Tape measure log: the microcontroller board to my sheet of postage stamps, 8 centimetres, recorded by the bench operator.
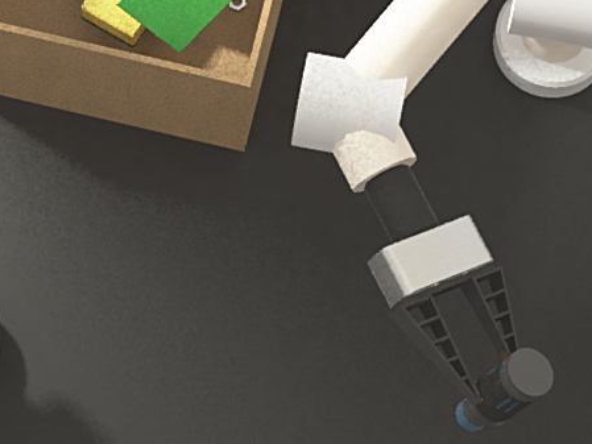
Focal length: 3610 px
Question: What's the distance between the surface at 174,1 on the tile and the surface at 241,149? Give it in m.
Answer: about 0.17 m

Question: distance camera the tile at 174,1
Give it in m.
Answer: about 3.43 m

